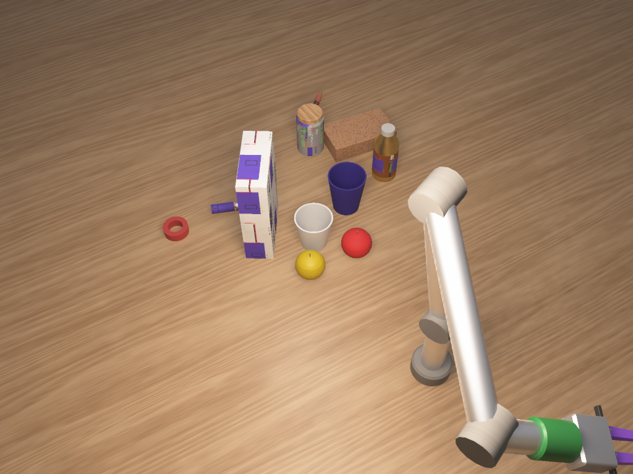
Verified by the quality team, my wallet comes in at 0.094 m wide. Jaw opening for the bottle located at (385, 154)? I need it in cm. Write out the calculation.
Depth ≈ 154.1 cm
Endpoints: (373, 151), (397, 154)
Apparent size = √((397 - 373)² + (154 - 151)²) = 24 px
Focal length ≈ 690 px
Actual size = depth × apparent size / focal length = 154.1 × 24 / 690 = 5.4 cm
